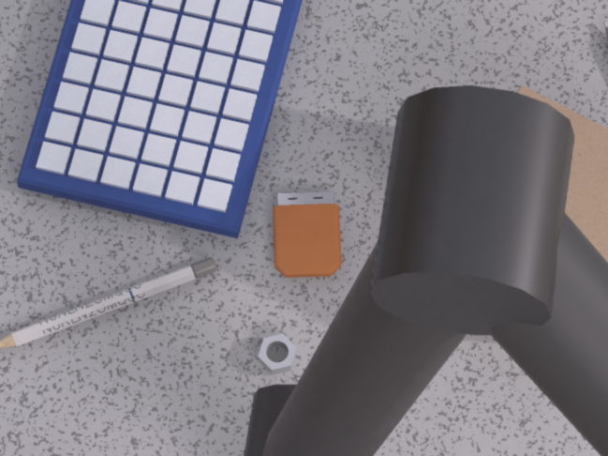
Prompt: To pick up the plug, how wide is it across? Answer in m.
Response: ~0.04 m

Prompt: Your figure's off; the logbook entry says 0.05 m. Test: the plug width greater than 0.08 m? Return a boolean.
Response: False

